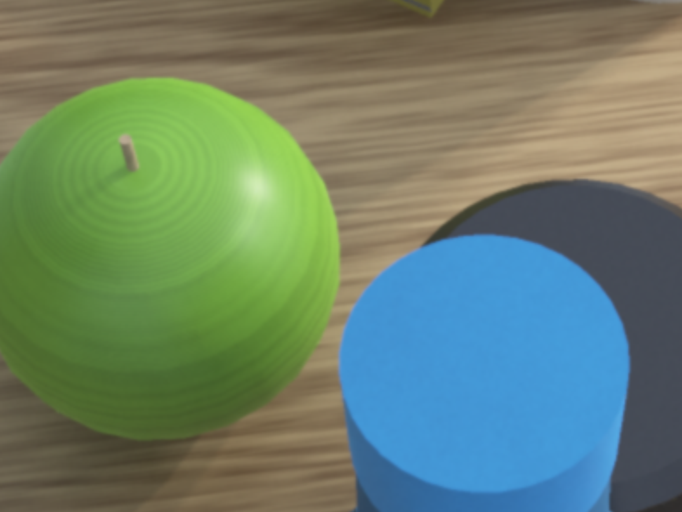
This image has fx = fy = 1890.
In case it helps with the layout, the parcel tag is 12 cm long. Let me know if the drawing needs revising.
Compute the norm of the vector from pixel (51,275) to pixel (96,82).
12 cm

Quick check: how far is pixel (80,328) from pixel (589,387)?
21.7 cm

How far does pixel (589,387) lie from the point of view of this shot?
19.2 cm

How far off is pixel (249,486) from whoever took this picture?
44.1 cm

